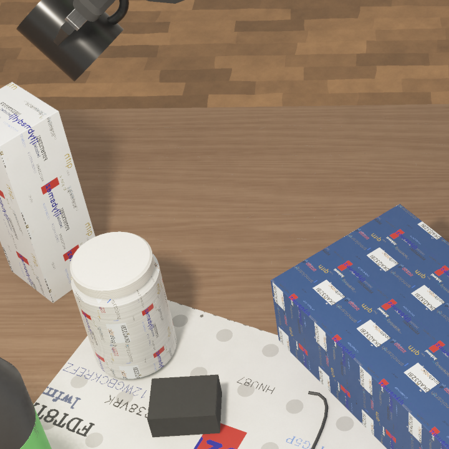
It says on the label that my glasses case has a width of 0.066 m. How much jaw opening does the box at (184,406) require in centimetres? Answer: 6.4 centimetres
